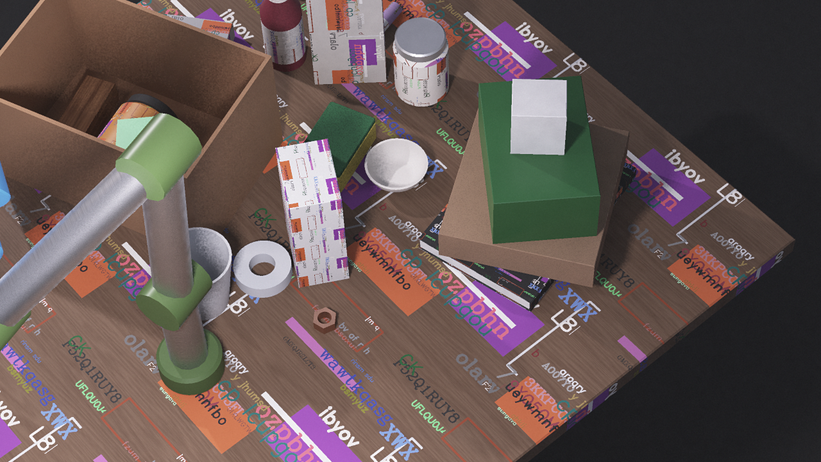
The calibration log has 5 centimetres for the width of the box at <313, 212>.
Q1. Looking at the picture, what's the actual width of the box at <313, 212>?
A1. 5 centimetres wide.

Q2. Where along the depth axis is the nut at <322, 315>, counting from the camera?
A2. 174 centimetres.

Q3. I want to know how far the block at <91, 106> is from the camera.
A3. 185 centimetres.

